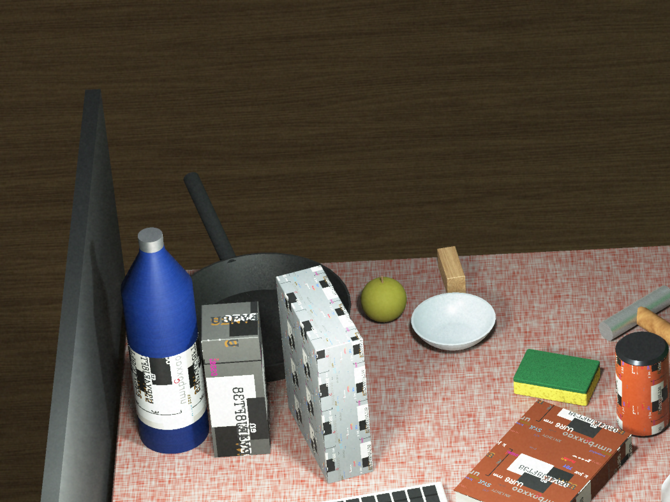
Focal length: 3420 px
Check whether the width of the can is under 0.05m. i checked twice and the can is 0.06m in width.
no
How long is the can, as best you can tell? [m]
roughly 0.12m
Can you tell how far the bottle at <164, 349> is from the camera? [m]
roughly 3.83m
